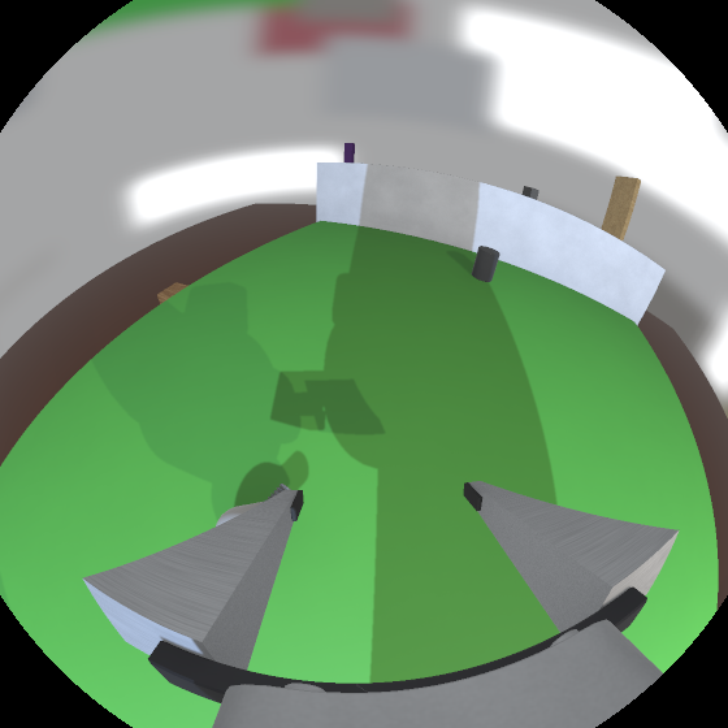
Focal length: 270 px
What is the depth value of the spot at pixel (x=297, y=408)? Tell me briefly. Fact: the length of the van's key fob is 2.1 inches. Looks like 6.9 inches.
